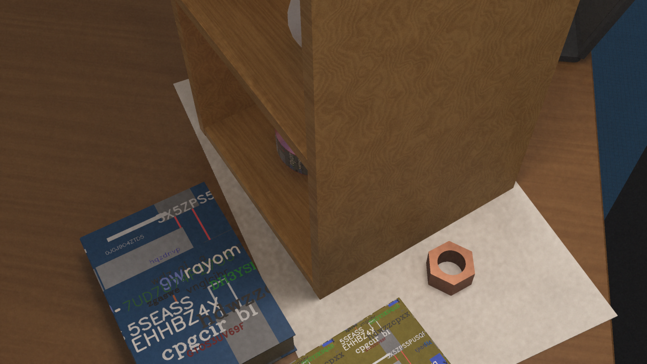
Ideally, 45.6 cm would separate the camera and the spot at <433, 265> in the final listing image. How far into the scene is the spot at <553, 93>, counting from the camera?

77.6 cm.

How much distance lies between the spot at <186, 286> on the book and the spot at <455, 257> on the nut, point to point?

23.7 cm.

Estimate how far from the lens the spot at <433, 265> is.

63 cm.

